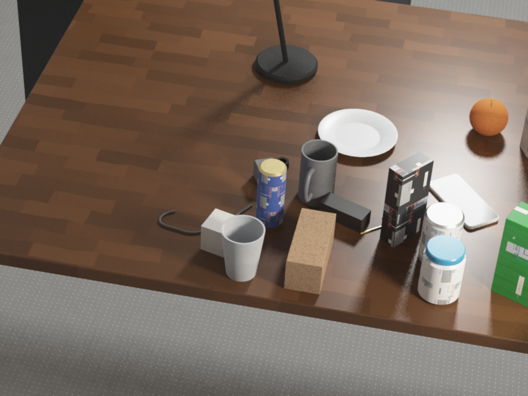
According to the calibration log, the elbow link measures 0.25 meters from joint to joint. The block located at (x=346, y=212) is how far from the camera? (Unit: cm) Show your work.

True span ≈ 10.2 cm
Endpoints: (320, 202), (369, 223)
Span in the image = √((369 - 320)² + (223 - 202)²) = 53 px
Focal length ≈ 1340 px
Distance = focal length × true span / span in the image = 1340 × 10.2 / 53 = 257.9 cm
